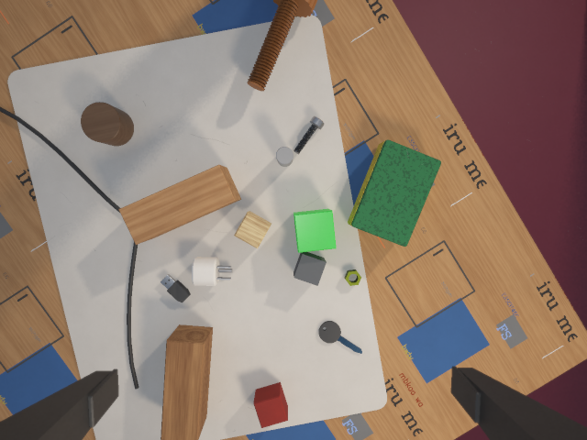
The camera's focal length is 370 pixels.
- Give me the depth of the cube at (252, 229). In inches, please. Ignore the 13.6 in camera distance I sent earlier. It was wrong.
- 15.1 in.
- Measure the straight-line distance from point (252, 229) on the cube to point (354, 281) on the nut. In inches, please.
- They're about 5.1 in apart.
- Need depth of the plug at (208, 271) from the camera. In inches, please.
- The plug at (208, 271) sits about 15.2 in away.
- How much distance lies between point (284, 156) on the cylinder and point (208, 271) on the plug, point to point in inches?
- ~5.7 in
